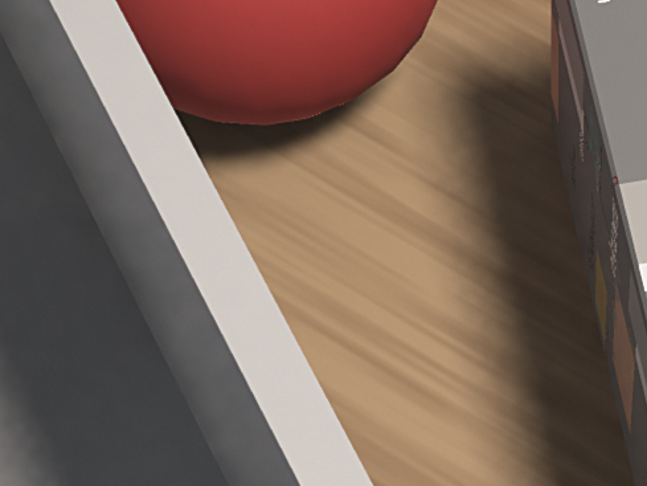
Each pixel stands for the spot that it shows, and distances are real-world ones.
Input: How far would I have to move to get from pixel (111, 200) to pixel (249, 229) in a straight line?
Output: 64 mm
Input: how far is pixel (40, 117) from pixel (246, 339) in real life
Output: 171 mm
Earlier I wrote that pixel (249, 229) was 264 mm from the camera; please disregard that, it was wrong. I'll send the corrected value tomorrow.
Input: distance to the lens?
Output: 568 mm
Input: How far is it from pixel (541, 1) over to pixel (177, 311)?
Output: 147 mm
